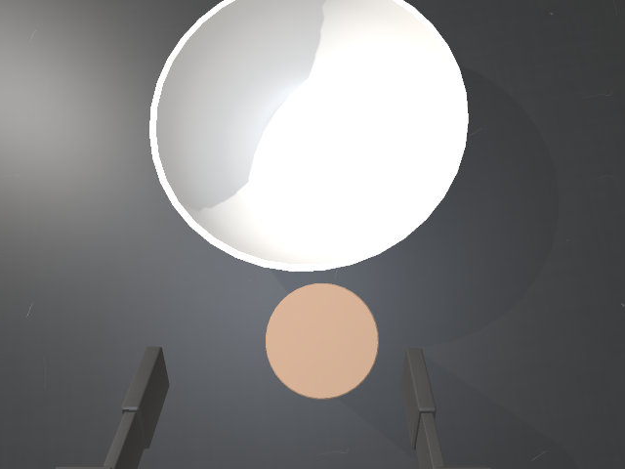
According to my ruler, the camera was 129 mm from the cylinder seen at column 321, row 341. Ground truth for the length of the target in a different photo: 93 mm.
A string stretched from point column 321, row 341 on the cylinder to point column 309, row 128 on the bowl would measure 97 mm.
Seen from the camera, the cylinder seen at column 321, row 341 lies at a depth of 129 mm.
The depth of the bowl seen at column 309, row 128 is 199 mm.
